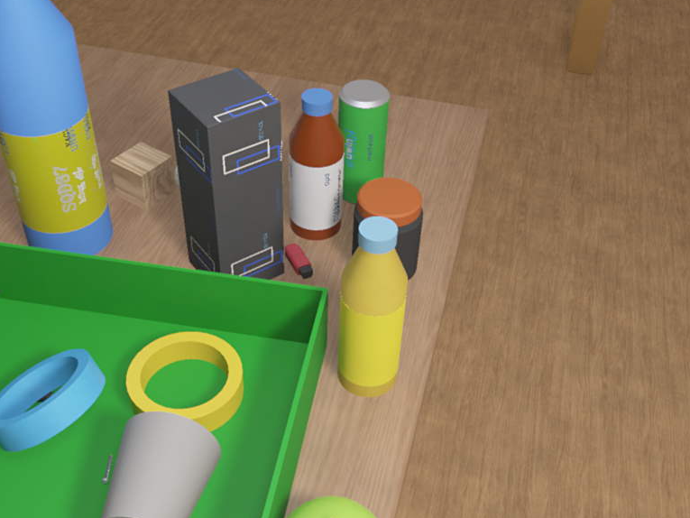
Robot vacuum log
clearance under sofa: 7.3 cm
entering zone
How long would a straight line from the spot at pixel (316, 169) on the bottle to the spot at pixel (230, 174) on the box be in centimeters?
12.5
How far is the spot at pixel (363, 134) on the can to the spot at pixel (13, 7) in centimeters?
35.5
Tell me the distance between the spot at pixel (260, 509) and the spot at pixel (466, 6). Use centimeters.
233.8
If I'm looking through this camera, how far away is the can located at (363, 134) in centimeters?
88.4
